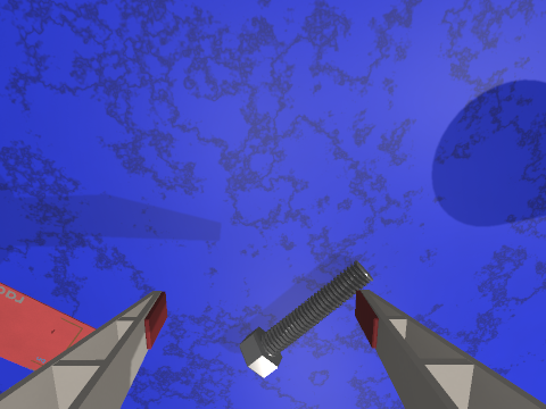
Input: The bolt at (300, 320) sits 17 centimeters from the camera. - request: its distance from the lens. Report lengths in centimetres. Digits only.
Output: 17
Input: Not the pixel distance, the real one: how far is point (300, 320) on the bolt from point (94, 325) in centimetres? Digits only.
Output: 11.4
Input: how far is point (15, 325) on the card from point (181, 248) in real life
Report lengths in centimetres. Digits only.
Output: 10.3
